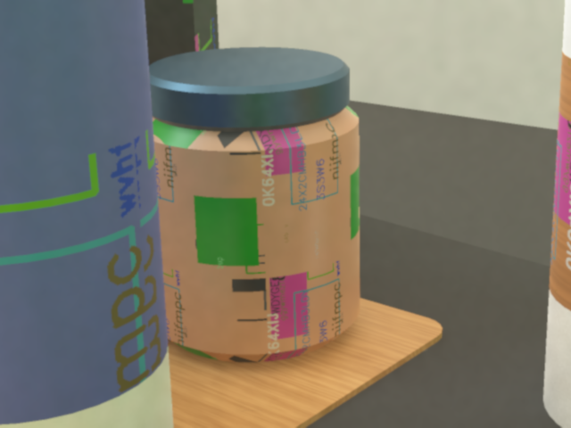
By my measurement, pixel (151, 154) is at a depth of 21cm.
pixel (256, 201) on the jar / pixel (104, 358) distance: 7.4cm
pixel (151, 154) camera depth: 21cm
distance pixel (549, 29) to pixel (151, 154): 232.9cm
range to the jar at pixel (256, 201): 26.6cm
